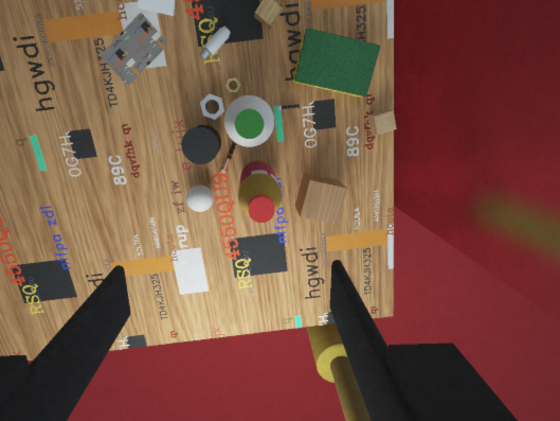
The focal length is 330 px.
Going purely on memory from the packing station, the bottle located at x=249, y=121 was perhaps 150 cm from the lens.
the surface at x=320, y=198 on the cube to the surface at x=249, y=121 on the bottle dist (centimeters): 19.7
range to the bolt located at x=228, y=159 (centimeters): 51
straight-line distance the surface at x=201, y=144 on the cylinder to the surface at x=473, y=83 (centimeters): 62.8
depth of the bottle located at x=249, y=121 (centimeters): 33.4
